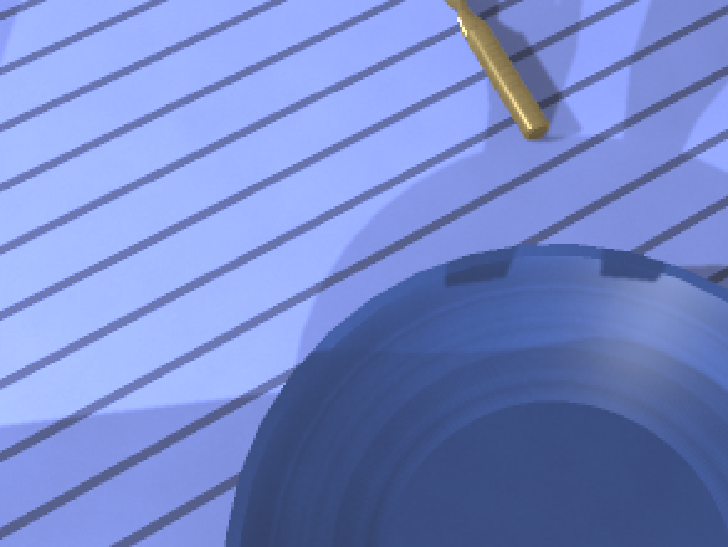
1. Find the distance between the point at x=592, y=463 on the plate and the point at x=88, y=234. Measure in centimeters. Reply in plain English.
Looks like 13.5 centimeters.
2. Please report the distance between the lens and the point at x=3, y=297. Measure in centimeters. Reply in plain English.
That's 25.9 centimeters.
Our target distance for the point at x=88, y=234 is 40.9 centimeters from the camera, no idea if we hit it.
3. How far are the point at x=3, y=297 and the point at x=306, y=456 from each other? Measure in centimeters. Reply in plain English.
About 9 centimeters apart.
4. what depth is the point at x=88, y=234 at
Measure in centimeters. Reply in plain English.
Roughly 26.5 centimeters.
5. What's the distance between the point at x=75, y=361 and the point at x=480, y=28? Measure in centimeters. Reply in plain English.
~13.4 centimeters
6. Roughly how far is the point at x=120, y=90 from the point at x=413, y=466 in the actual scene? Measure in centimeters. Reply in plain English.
~12.8 centimeters
